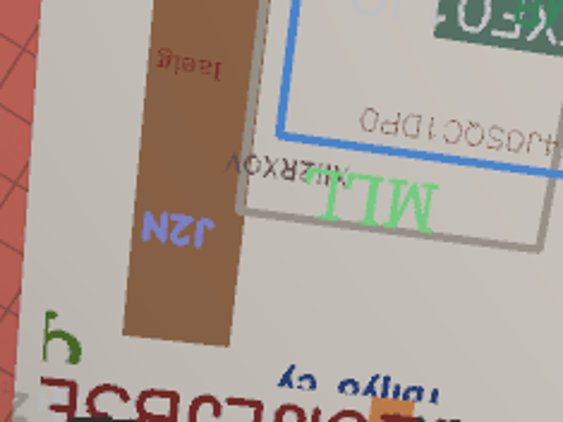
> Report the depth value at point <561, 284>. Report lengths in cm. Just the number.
20.1
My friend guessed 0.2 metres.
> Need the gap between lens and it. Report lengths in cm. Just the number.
20.1
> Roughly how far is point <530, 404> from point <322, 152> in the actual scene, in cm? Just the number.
5.9
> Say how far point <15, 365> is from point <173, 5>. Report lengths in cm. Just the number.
6.7
